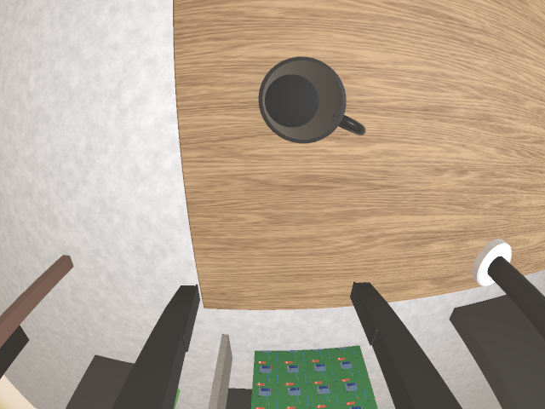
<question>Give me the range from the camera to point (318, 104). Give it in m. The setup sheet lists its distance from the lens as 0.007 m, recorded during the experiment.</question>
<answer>0.007 m can't be right. It looks like about 0.289 m.</answer>
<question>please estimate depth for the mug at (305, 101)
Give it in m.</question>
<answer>0.288 m</answer>
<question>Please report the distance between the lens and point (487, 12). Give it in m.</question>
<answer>0.233 m</answer>
